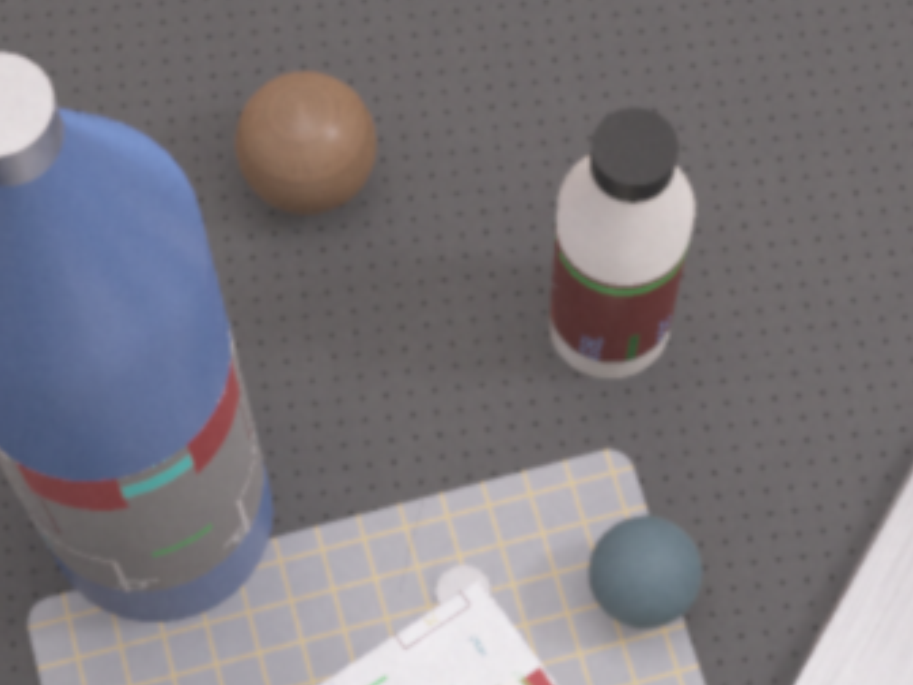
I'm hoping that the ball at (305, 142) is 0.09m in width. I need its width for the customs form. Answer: 0.05m
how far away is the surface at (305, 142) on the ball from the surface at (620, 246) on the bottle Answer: 0.15m
